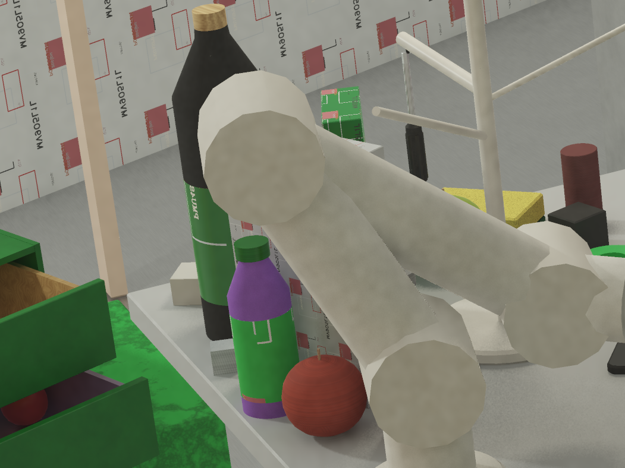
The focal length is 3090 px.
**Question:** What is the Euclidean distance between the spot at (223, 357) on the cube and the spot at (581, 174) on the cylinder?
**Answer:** Approximately 0.43 metres.

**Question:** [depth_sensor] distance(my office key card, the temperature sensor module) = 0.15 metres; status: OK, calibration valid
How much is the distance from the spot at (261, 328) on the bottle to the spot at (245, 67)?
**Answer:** Approximately 0.26 metres.

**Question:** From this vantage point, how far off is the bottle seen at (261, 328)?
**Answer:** Approximately 2.65 metres.

